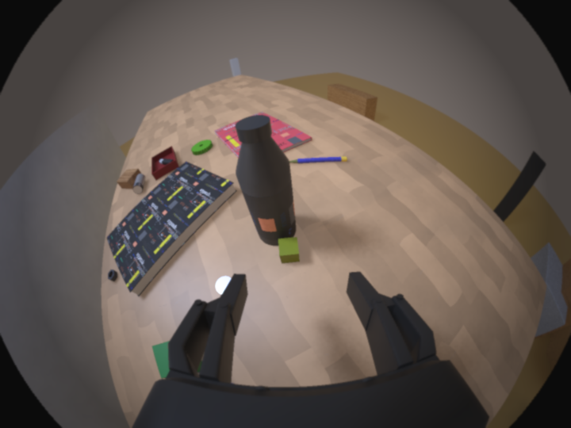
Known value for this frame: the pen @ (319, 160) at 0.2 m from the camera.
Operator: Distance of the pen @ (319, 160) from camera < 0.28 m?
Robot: yes
